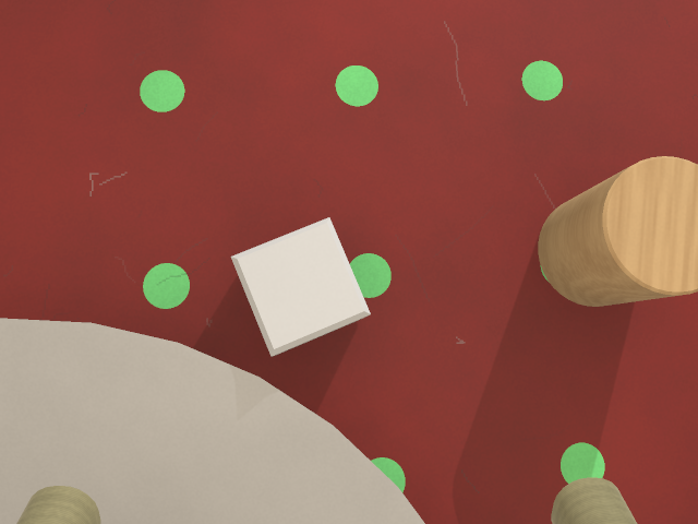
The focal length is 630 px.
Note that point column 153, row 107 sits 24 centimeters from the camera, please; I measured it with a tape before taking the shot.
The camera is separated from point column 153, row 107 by 24 centimeters.
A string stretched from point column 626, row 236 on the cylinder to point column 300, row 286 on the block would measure 10 centimeters.
